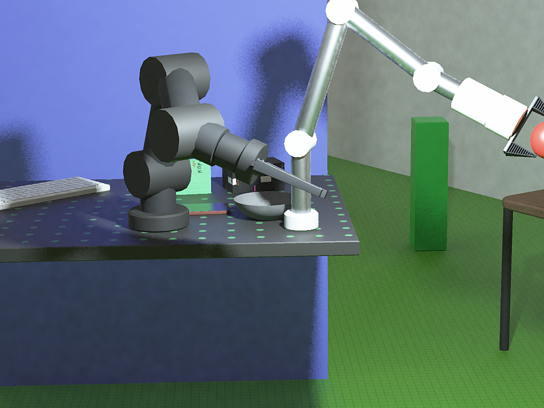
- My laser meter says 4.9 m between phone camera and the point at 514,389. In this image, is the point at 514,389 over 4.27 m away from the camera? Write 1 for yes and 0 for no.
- 1
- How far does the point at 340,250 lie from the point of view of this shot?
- 3.56 m
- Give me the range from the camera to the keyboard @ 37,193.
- 4.07 m
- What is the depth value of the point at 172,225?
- 3.67 m
